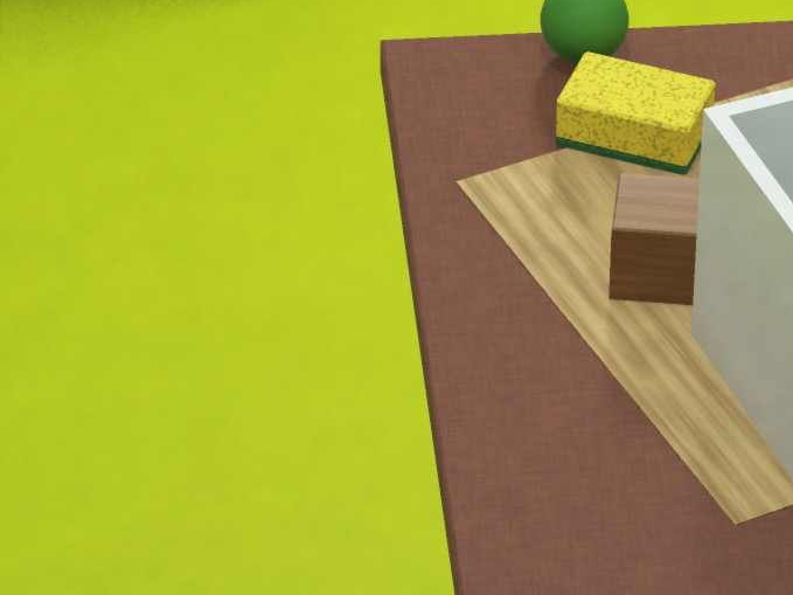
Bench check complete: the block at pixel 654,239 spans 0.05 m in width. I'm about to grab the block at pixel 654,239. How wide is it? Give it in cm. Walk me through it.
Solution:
Real span = 5.0 cm (as stated)
No estimate is needed, so the answer is 5.0 cm.
